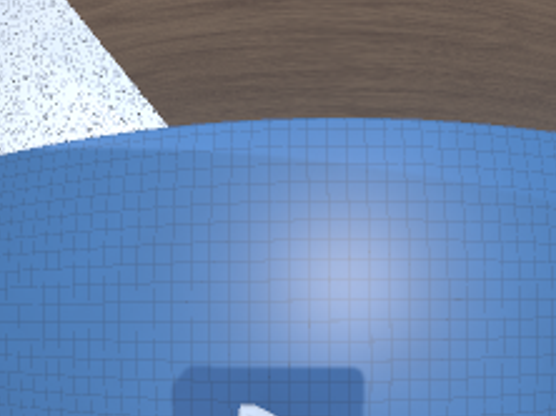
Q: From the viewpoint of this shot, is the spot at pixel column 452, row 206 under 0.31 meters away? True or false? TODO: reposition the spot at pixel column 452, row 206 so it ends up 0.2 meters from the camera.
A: True
